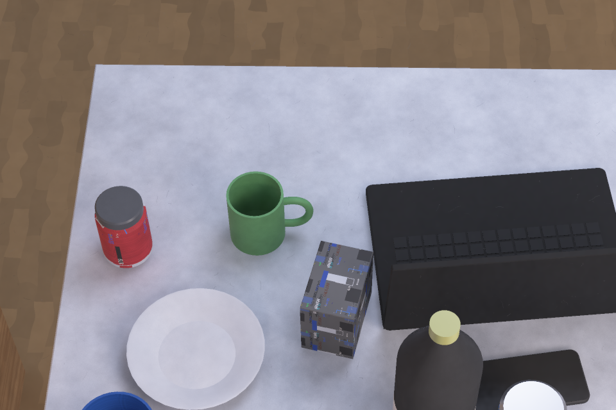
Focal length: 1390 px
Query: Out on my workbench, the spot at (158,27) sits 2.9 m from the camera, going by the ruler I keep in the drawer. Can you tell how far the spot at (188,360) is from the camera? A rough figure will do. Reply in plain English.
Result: The distance between the lens and the spot at (188,360) is 1.5 m.
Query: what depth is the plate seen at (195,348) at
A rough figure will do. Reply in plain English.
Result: The depth of the plate seen at (195,348) is 1.5 m.
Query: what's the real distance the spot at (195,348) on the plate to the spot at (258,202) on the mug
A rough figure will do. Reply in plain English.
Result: Measured in 3D, the distance from the spot at (195,348) on the plate to the spot at (258,202) on the mug is 0.2 m.
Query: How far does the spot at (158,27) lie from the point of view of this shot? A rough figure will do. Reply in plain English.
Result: The depth of the spot at (158,27) is 2.9 m.
